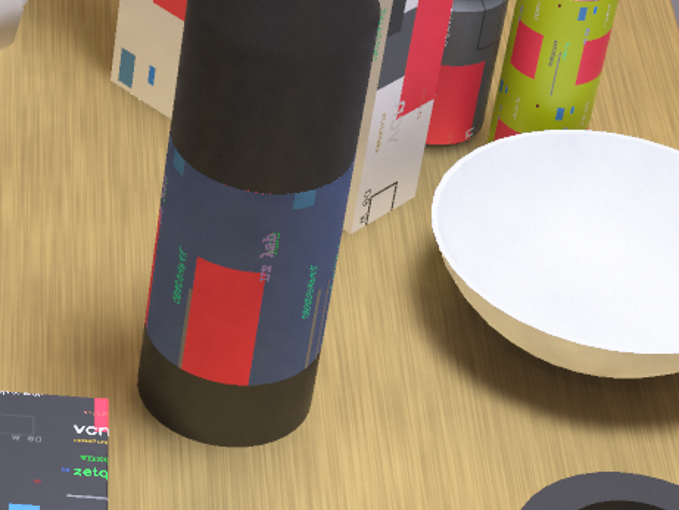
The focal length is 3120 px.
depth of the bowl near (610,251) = 168.5 centimeters.
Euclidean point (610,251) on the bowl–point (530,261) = 4.6 centimeters.
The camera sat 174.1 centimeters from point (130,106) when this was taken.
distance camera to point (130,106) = 174.1 centimeters.
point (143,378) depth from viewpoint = 153.6 centimeters.
